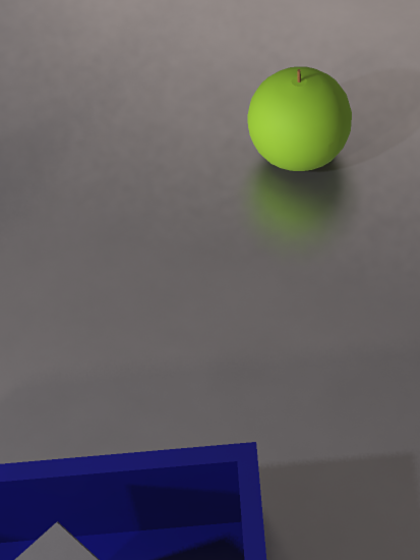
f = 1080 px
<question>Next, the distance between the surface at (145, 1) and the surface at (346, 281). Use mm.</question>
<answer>My estimate is 374mm.</answer>
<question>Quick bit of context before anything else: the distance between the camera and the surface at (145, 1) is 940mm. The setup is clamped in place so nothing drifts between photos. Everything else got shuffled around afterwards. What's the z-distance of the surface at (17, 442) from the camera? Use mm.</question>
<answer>That's 663mm.</answer>
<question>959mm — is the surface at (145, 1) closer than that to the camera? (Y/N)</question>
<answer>Y.</answer>
